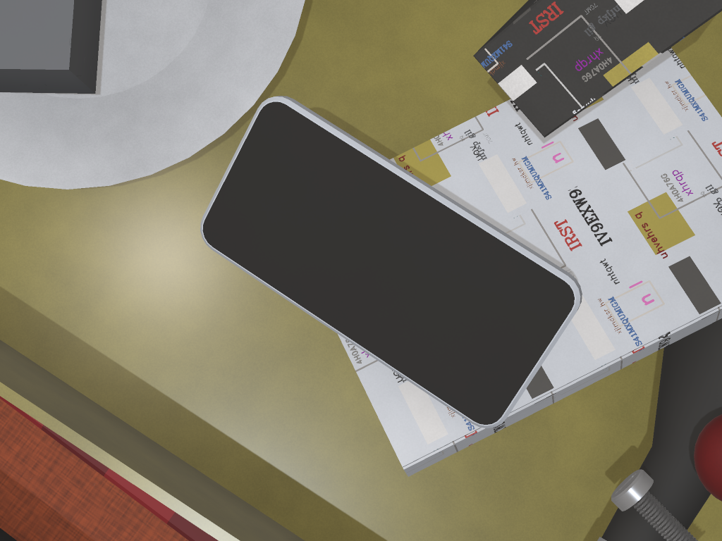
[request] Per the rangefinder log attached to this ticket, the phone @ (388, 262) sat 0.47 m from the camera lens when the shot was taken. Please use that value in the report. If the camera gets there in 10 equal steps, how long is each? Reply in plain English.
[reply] It works out to 0.047 m.
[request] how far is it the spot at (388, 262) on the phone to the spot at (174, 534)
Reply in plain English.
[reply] It comes to 1.058 m.
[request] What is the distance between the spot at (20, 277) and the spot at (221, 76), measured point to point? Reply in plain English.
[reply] It comes to 0.139 m.
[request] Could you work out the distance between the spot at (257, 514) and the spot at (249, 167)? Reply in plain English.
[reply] It comes to 0.166 m.
